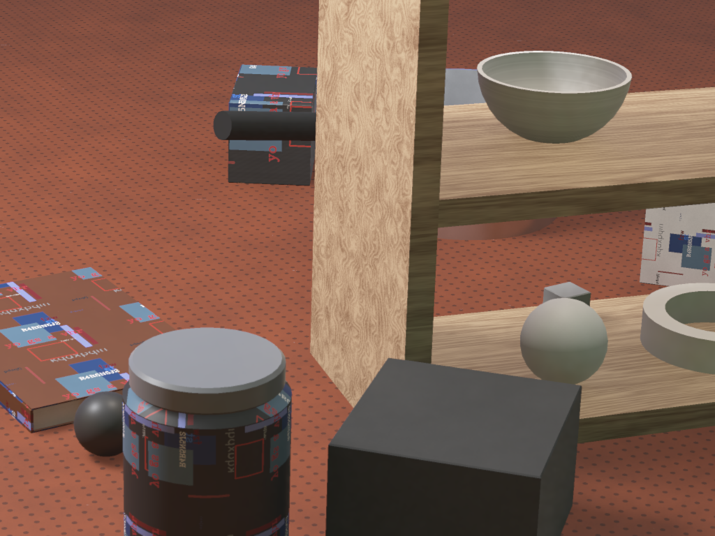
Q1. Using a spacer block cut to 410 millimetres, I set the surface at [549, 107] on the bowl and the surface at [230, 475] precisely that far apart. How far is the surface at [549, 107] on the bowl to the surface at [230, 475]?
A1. 410 millimetres

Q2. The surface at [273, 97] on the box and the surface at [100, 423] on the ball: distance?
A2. about 638 millimetres

